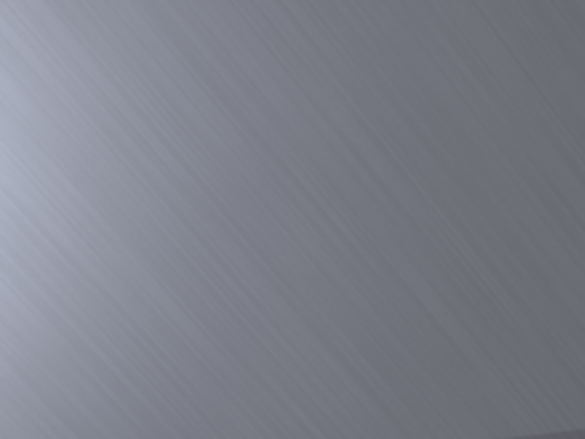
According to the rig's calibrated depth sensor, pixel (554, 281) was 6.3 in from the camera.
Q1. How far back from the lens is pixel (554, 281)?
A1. 6.3 in

